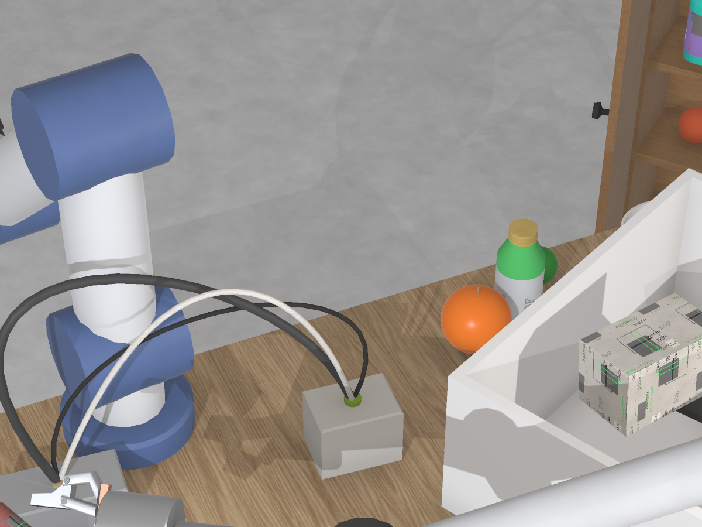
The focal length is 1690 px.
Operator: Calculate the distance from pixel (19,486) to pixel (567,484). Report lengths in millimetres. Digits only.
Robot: 595
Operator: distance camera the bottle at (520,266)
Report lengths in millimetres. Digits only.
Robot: 1732
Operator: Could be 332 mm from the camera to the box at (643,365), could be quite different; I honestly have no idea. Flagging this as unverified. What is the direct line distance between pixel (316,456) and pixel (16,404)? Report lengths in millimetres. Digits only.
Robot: 1388
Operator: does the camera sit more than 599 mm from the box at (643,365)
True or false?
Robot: true
